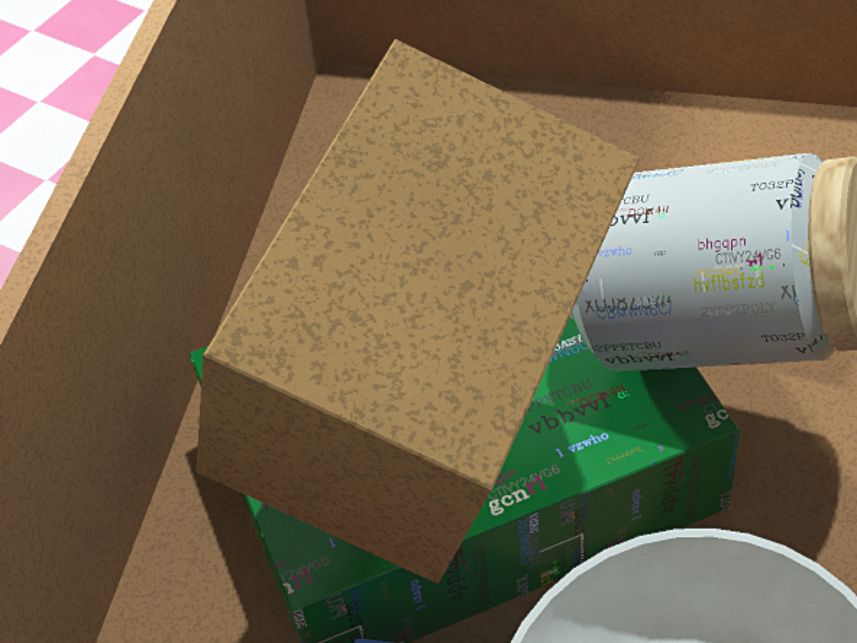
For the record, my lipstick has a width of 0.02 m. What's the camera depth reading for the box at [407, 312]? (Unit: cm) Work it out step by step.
Actual size ≈ 9.6 cm
Opposite edges: (270, 243), (544, 374)
Size in the image = √((544 - 270)² + (374 - 243)²) = 304 px
Focal length ≈ 1400 px
Distance = focal length × actual size / size in the image = 1400 × 9.6 / 304 = 44.2 cm
